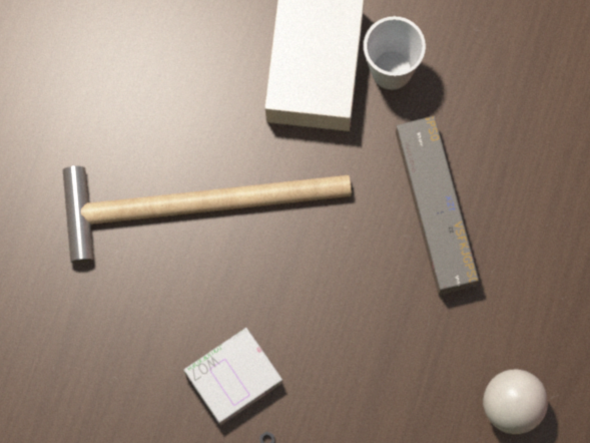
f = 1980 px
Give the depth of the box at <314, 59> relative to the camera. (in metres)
Somewhere near 2.29 metres.
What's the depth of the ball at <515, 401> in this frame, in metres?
The depth is 2.19 metres.
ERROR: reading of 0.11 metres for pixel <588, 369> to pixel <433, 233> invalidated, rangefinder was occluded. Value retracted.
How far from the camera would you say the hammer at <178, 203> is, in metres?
The depth is 2.29 metres.
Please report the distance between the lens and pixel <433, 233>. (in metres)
Somewhere near 2.27 metres.
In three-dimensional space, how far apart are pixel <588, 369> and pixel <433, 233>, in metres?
About 0.24 metres, straight-line.
